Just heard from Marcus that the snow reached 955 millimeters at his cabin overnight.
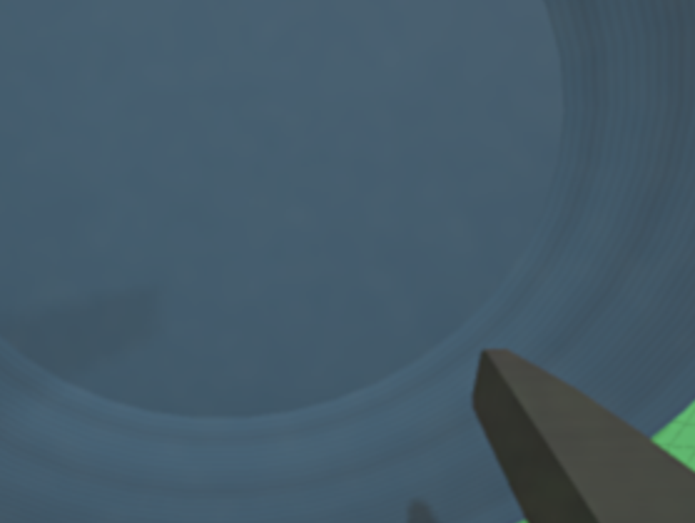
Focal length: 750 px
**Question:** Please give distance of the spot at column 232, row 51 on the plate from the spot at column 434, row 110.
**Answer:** approx. 43 millimeters

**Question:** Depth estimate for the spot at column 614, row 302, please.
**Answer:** approx. 184 millimeters

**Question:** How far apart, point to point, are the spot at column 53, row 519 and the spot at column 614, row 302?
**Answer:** approx. 143 millimeters

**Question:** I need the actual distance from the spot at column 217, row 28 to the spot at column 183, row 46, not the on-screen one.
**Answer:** approx. 7 millimeters

